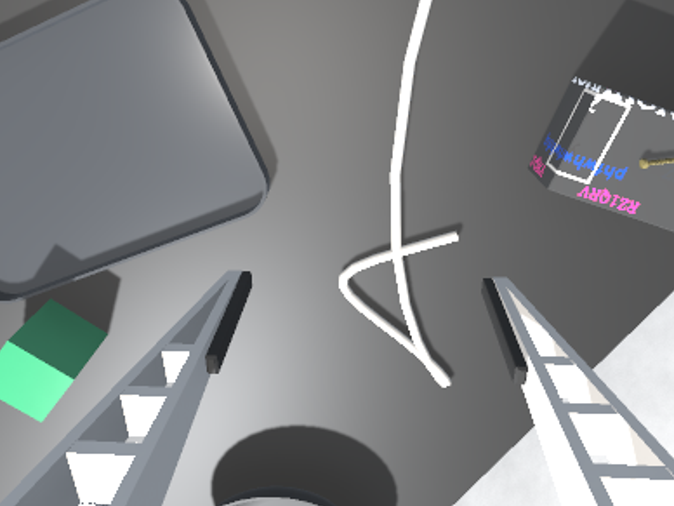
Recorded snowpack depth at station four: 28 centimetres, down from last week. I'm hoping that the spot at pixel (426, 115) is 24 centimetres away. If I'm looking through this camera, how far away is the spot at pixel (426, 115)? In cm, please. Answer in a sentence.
The camera sees the spot at pixel (426, 115) at a depth of 31.2 cm.

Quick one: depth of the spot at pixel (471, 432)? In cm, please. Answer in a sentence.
Measured from the camera, the spot at pixel (471, 432) is 43.3 cm away.

